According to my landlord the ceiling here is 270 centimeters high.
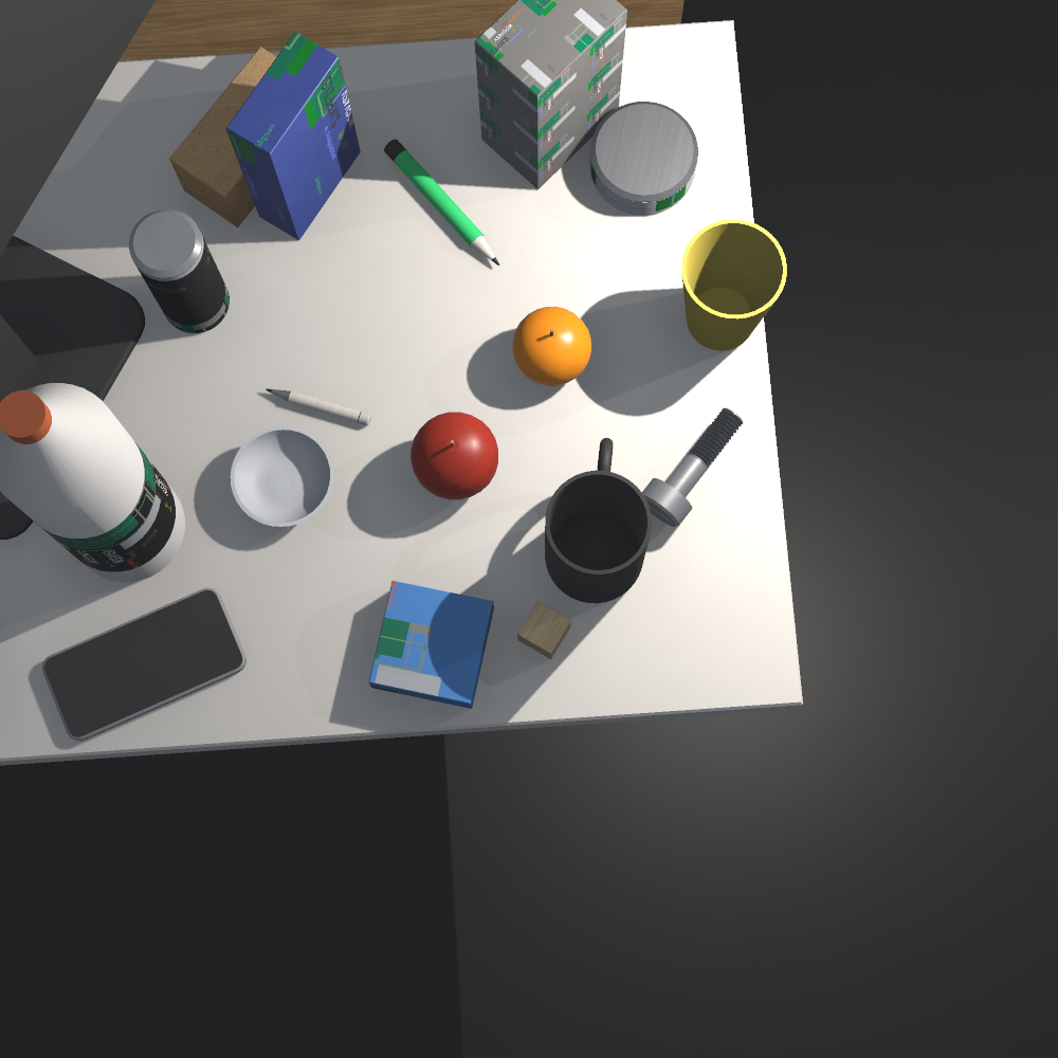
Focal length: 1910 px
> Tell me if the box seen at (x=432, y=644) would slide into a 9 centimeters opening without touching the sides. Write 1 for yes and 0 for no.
1
